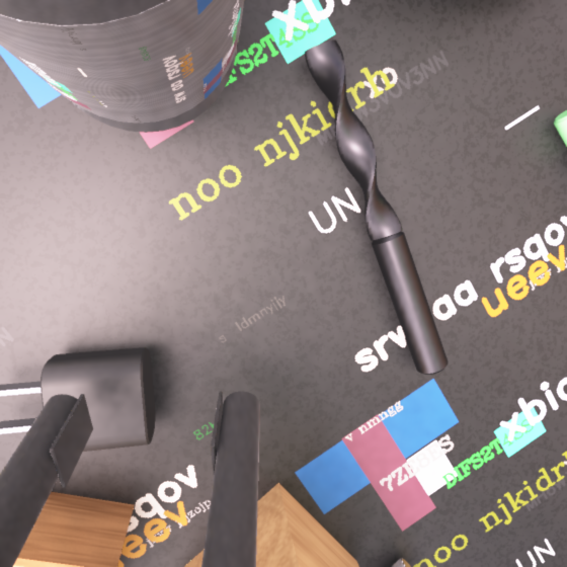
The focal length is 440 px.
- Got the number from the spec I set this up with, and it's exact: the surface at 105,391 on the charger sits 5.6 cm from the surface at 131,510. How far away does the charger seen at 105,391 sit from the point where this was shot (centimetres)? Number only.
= 14.1
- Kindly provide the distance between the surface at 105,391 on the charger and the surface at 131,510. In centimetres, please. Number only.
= 5.6
